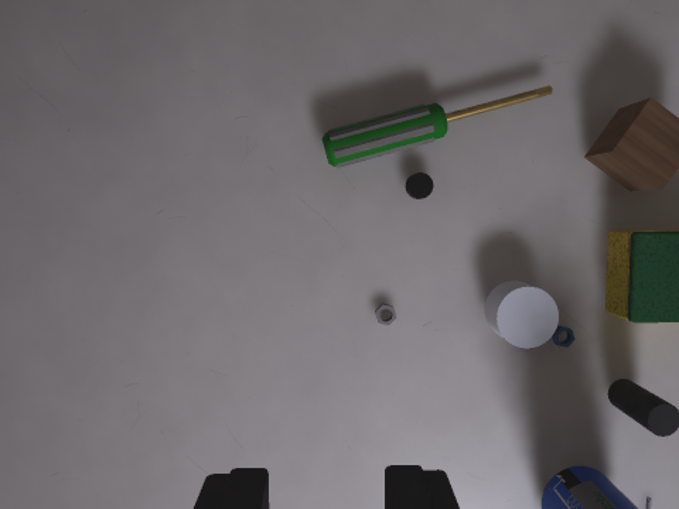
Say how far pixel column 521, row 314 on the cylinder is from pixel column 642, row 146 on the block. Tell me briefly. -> Estimated: 13 cm.
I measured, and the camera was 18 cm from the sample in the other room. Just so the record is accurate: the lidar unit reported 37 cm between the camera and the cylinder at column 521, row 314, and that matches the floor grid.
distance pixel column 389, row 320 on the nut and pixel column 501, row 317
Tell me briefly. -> Straight line: 7 cm.
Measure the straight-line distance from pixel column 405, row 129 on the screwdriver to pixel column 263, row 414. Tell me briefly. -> 22 cm
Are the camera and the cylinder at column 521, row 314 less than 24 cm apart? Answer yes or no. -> no
